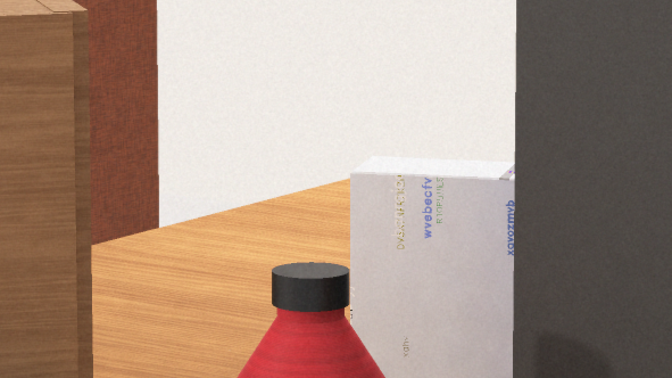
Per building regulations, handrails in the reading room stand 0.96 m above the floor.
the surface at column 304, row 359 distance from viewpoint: 1.3 m
